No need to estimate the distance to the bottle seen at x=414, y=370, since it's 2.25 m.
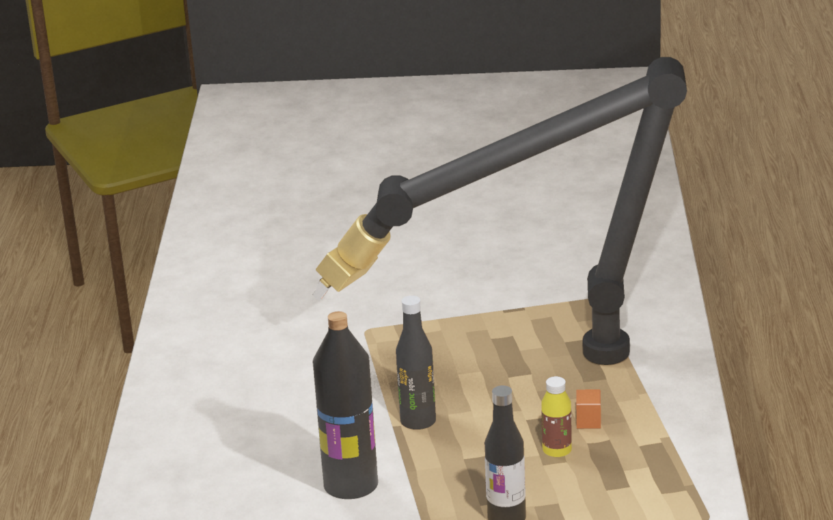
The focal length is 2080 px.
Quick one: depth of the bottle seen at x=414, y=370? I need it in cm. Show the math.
Depth = 225.0 cm (given)
Answer: 225.0 cm
